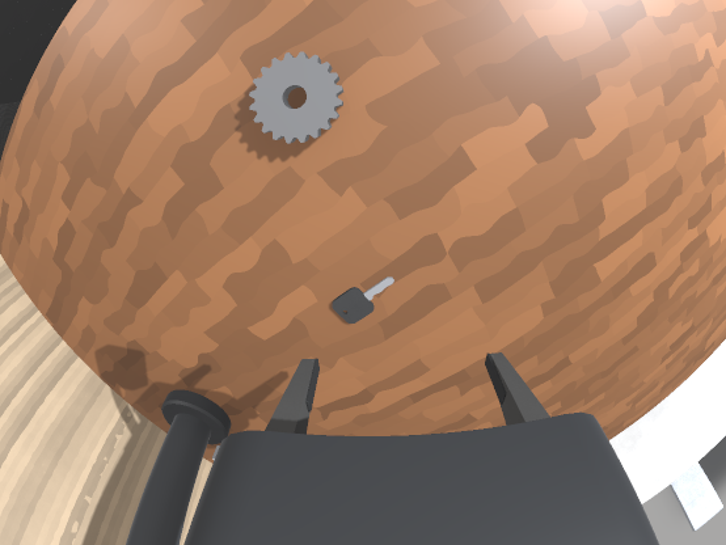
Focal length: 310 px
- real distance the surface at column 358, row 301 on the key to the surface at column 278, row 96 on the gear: 16.1 centimeters
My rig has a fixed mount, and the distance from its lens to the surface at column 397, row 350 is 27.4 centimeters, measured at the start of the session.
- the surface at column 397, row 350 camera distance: 27.4 centimeters
